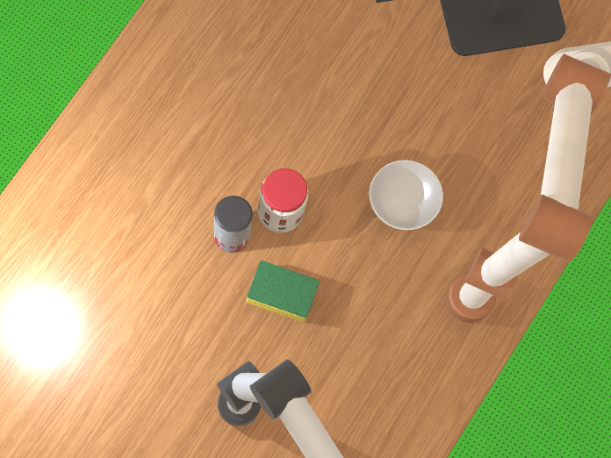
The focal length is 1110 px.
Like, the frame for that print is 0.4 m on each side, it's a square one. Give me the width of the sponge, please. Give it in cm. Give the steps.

Distance from the camera ≈ 195.6 cm
Opposite edges: (253, 281), (312, 301)
Span in pixels = √((312 − 253)² + (301 − 281)²) = 62 px
Actual span = distance from the camera × span in pixels ÷ focal length = 195.6 × 62 ÷ 1110 = 10.9 cm
